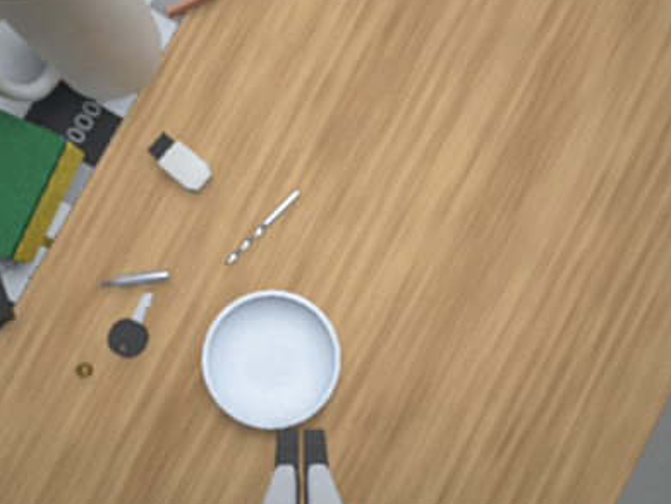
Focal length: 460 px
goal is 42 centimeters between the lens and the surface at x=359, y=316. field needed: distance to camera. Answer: It's about 33.1 centimeters away.
